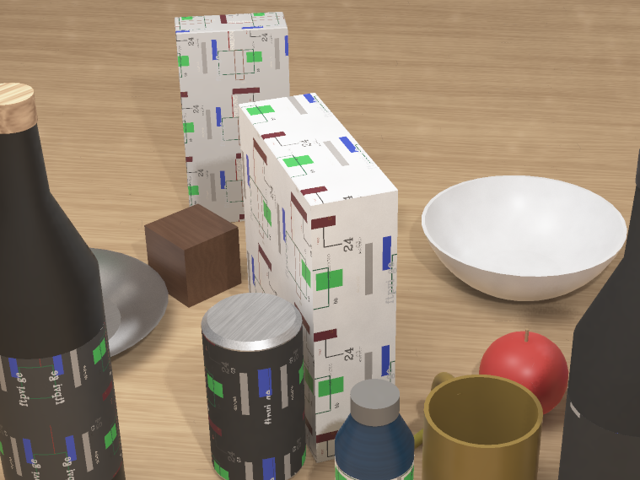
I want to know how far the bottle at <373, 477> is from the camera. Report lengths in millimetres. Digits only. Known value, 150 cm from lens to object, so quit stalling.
1500
